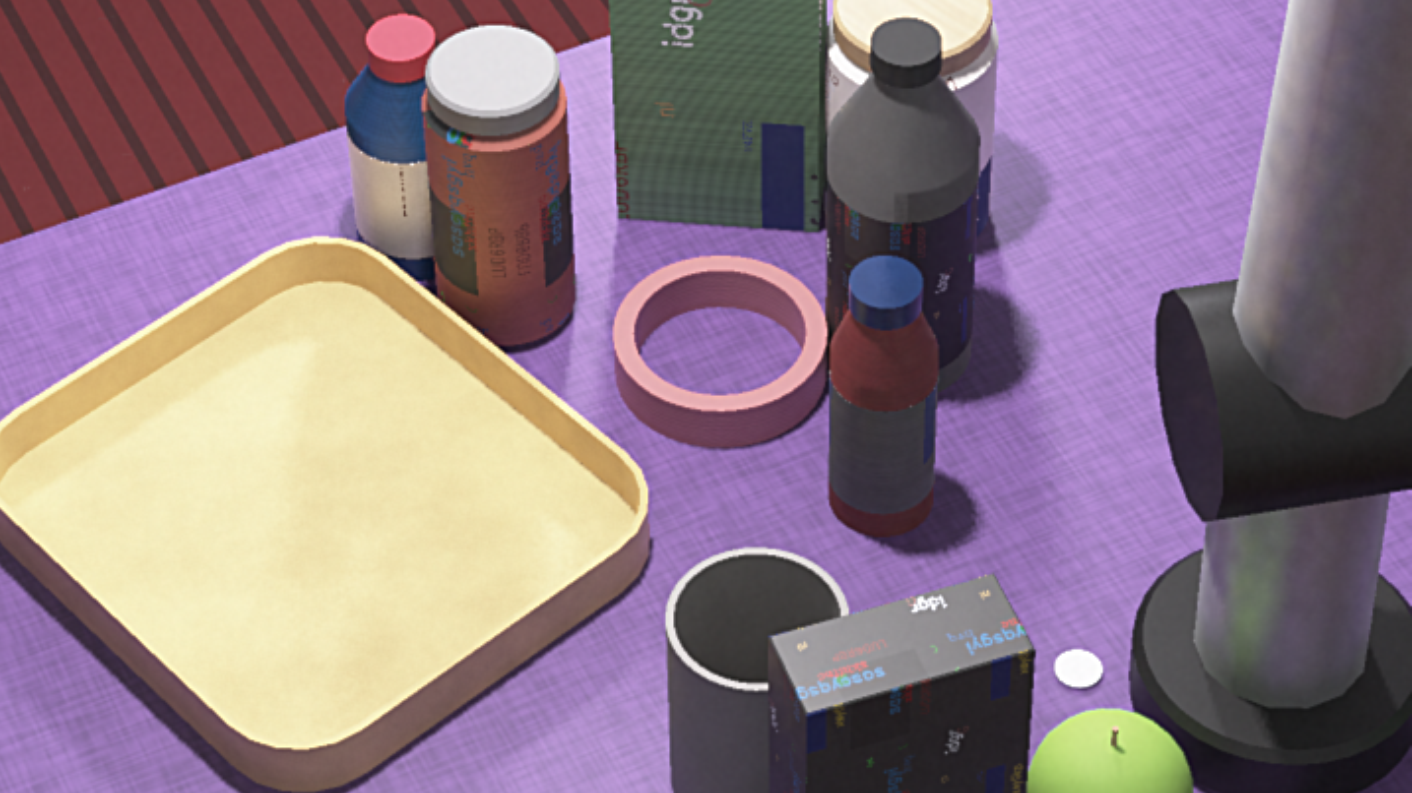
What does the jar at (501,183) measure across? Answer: 6cm
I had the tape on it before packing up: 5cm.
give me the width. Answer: 5cm
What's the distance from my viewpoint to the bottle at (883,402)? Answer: 142cm
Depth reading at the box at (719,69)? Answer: 153cm
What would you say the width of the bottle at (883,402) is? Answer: 4cm
